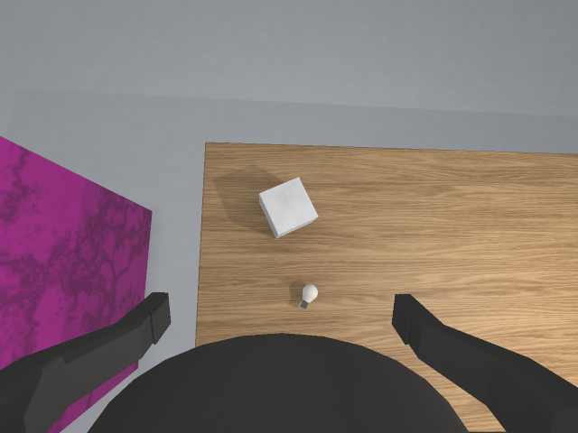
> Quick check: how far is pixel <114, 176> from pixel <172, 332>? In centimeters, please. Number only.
66
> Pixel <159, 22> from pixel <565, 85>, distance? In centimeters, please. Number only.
214.2
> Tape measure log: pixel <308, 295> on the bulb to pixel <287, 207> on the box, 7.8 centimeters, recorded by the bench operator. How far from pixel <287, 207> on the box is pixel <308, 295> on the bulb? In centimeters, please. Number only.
7.8
